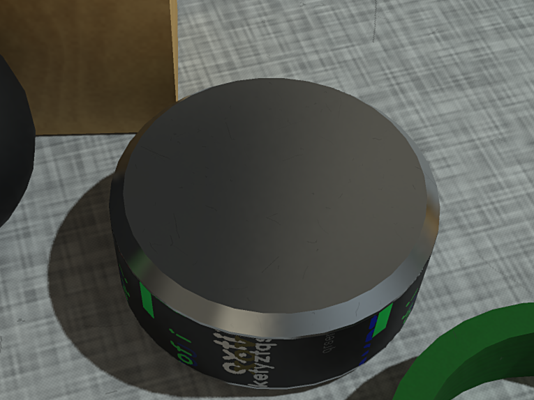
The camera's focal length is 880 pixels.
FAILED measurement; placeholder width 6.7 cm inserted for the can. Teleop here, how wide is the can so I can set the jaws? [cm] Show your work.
Depth: about 22.1 cm
Endpoints: (112, 179), (421, 282)
Apparent size = sqrt((421 - 112)^2 + (282 - 179)^2) = 326 px
Physical size = depth * apparent size / focal length = 22.1 * 326 / 880 = 8.2 cm
